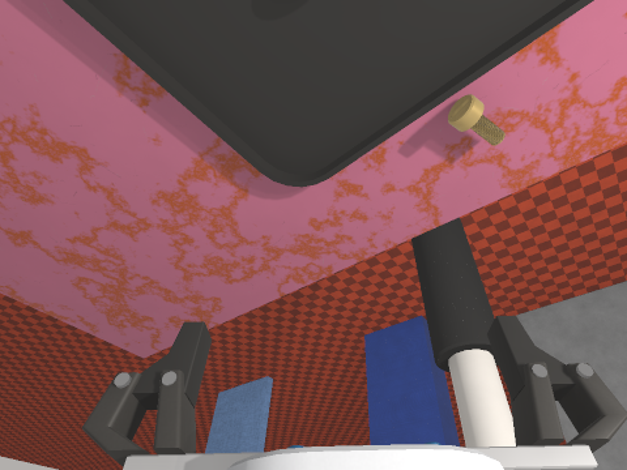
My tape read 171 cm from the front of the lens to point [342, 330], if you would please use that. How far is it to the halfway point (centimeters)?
85.5 cm.
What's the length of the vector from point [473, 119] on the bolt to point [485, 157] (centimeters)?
About 5.6 cm.
